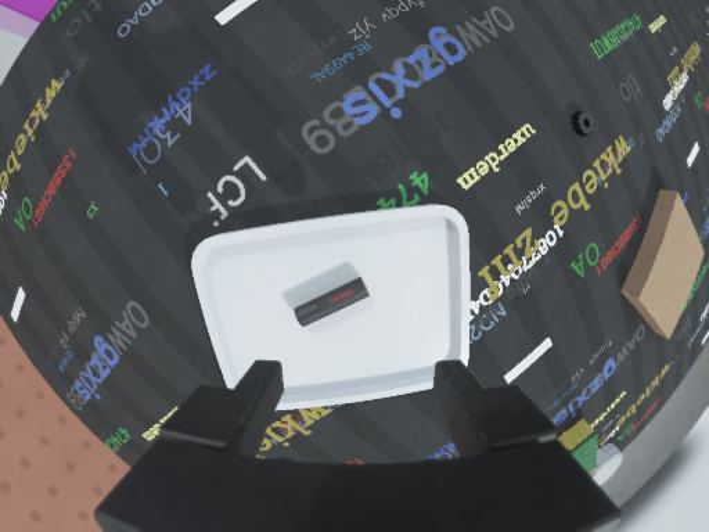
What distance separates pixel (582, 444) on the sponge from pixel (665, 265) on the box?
approx 0.223 m
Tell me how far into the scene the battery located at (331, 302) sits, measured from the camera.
Roughly 0.195 m from the viewpoint.
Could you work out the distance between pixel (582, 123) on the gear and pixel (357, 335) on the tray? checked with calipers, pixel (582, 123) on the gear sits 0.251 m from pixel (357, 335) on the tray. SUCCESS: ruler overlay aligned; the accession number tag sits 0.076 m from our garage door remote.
From what you told me, 0.251 m.
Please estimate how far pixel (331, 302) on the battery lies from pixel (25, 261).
I get 0.314 m.
